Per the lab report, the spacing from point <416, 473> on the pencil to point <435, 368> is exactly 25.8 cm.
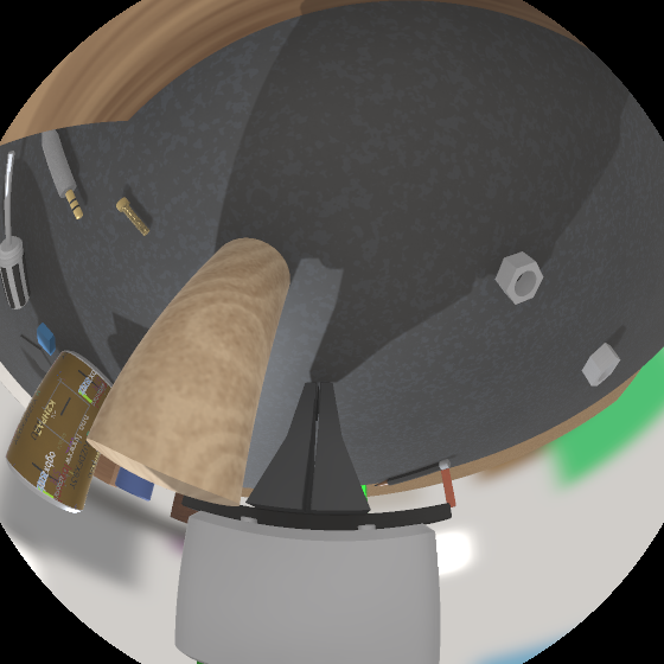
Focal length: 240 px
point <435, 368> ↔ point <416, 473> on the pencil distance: 25.8 cm
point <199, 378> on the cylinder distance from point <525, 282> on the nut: 14.5 cm
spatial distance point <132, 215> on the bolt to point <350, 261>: 10.7 cm
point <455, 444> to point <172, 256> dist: 33.3 cm
